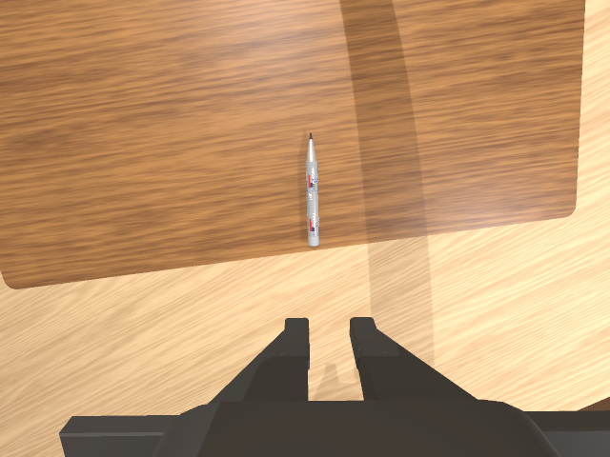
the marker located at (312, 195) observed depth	39.9 centimeters
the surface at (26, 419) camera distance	48 centimeters
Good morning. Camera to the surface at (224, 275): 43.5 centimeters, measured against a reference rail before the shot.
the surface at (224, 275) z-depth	43.5 centimeters
